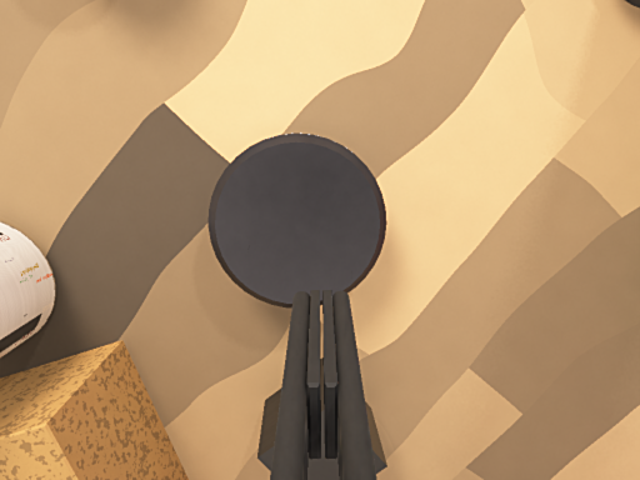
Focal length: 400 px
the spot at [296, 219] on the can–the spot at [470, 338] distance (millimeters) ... 137
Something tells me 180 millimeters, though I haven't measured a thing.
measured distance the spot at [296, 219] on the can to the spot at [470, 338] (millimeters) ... 137
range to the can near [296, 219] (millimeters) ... 185
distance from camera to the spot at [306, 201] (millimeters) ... 184
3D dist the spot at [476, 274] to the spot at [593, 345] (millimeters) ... 92
